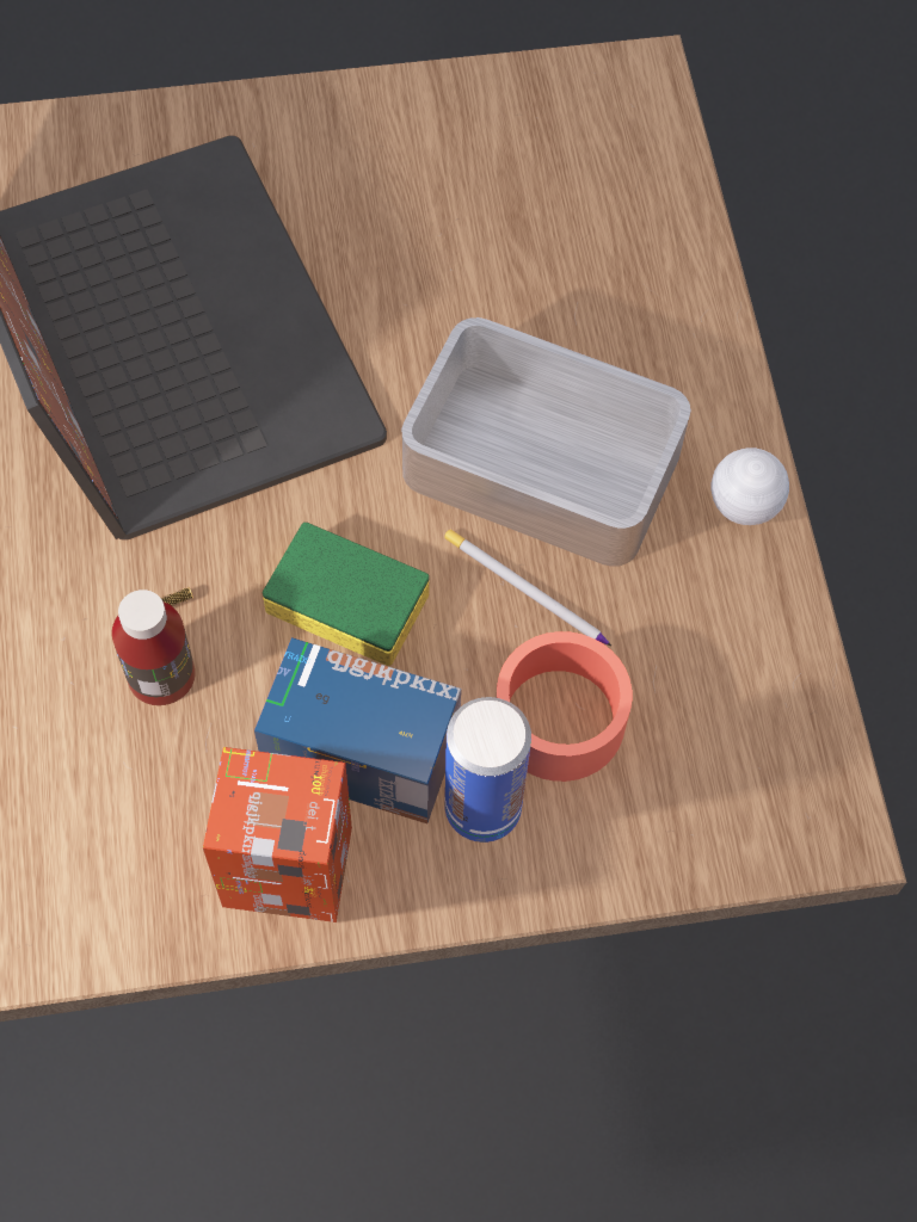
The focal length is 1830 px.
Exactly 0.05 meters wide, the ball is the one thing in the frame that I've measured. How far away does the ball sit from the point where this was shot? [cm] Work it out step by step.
True span = 5.0 cm (your figure)
Endpoints: (722, 513), (777, 459)
Apparent span = √((777 − 722)² + (513 − 459)²) = 77 px
Depth = focal length × true span / apparent span = 1830 × 5.0 / 77 = 118.8 cm
